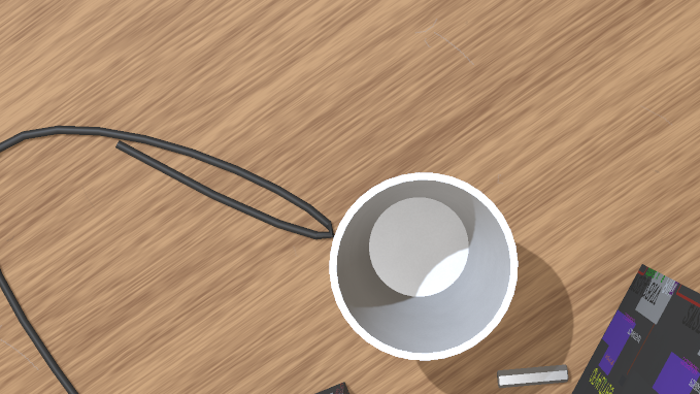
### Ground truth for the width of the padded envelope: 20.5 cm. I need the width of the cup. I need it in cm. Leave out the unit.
7.6

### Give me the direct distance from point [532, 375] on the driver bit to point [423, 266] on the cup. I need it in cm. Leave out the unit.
7.4

